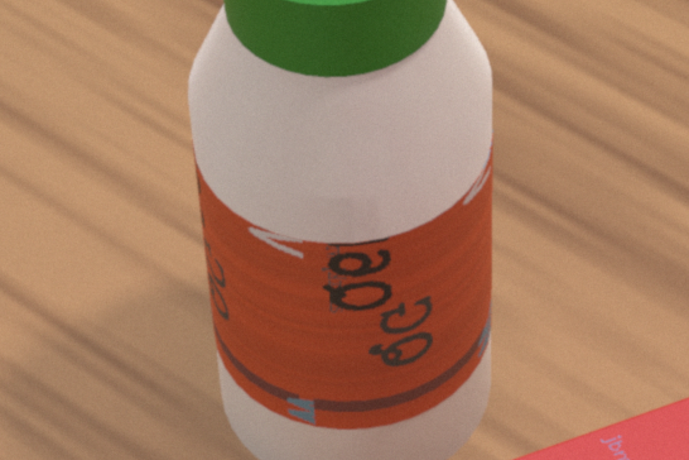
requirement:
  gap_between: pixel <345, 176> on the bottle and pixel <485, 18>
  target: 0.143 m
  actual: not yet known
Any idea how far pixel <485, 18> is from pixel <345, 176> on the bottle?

0.124 m.

